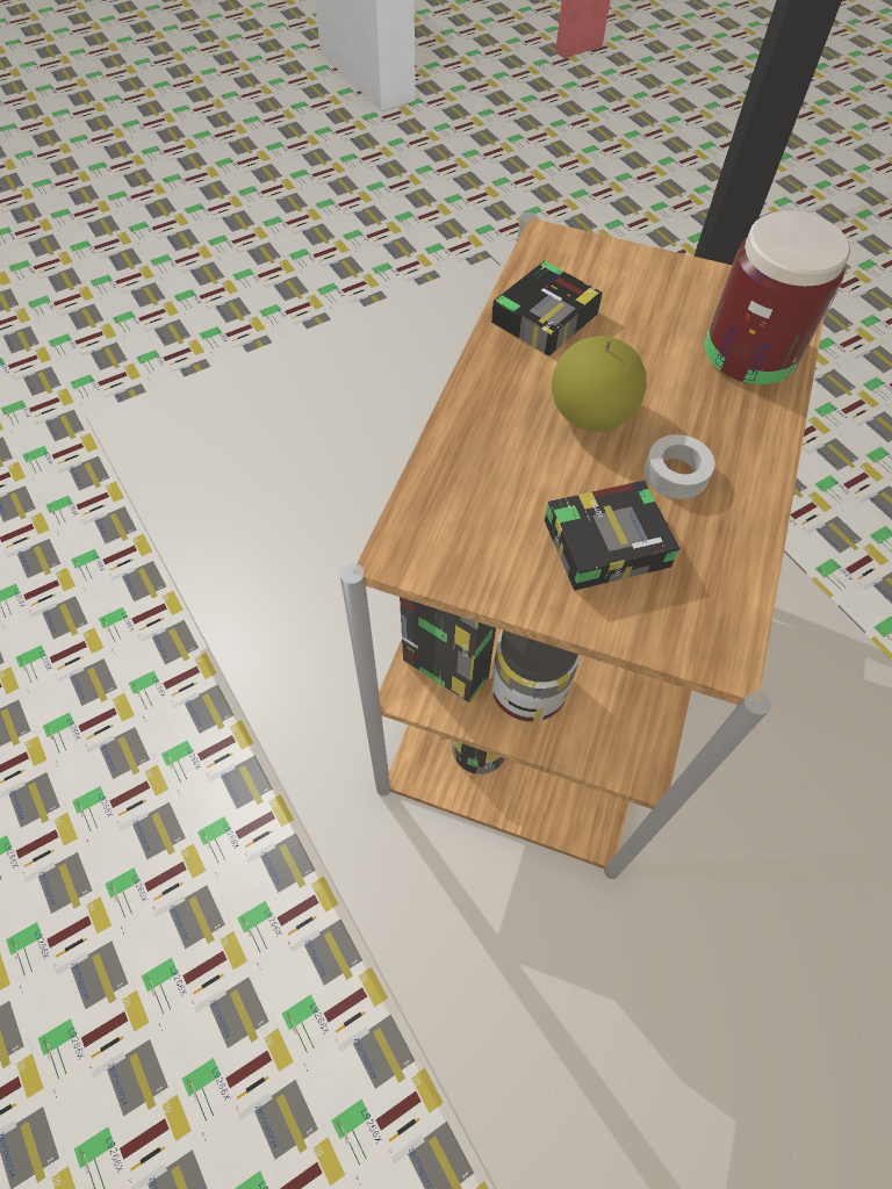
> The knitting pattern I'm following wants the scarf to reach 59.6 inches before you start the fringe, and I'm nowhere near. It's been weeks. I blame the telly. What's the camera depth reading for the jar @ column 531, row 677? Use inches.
30.1 inches
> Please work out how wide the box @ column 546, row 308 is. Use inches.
3 inches
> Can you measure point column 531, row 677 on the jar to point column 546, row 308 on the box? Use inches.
13.5 inches
